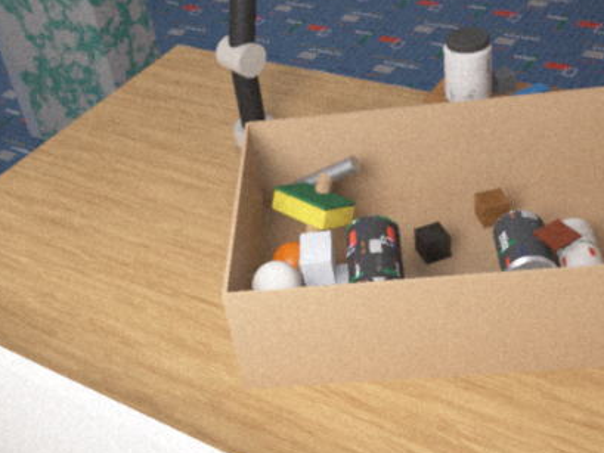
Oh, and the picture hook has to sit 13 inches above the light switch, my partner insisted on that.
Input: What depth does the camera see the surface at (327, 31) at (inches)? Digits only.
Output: 149.9
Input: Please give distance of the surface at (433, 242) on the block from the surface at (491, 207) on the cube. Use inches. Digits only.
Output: 4.6
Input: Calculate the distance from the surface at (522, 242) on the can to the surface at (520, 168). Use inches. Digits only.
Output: 9.2
